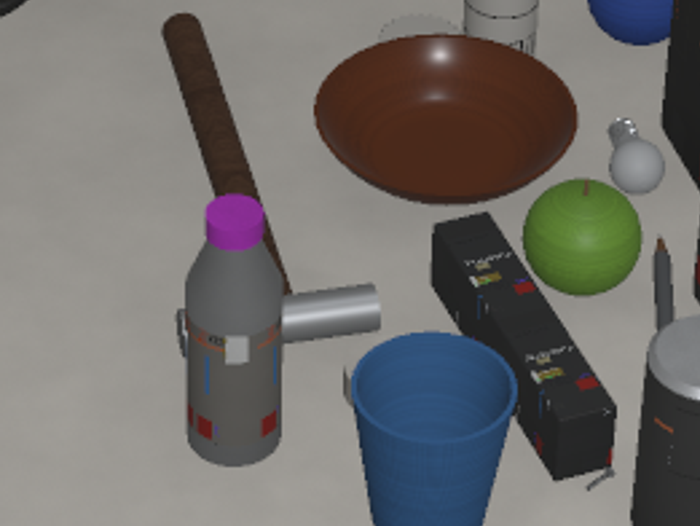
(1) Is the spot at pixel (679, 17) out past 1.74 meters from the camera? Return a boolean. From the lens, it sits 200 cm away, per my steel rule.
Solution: true
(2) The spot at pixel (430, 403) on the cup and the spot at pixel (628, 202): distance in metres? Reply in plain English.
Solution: A string stretched from the spot at pixel (430, 403) on the cup to the spot at pixel (628, 202) would measure 0.19 meters.
